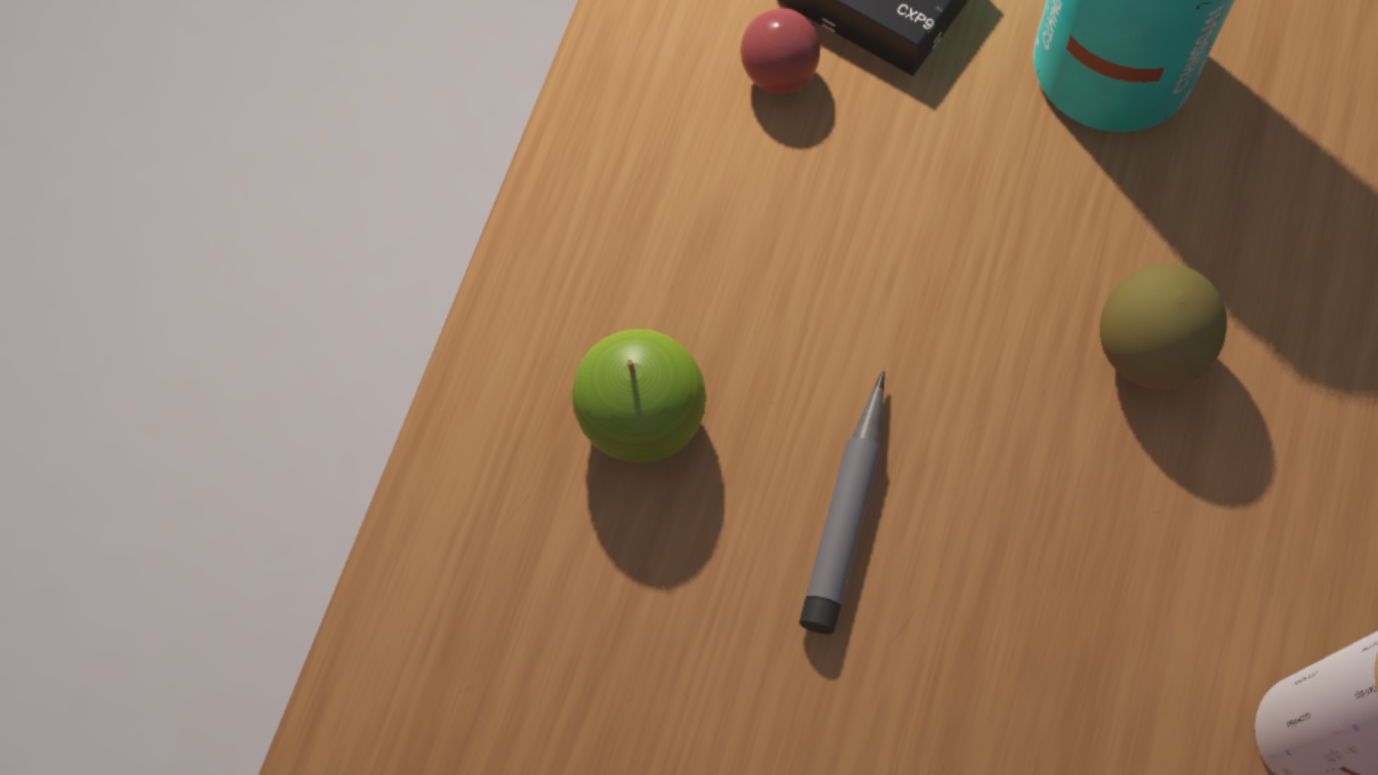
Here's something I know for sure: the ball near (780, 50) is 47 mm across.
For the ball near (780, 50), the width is 47 mm.
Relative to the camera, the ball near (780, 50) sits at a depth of 792 mm.
